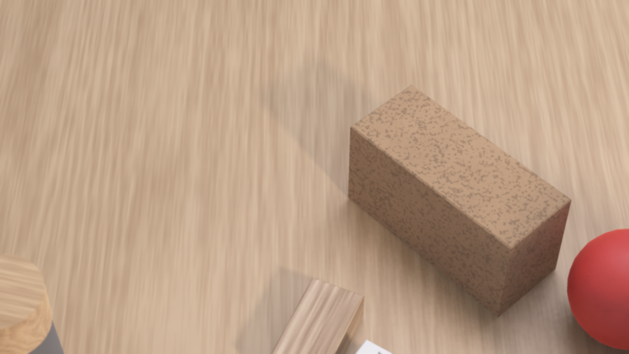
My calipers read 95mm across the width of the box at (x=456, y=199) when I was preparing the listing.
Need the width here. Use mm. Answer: 95
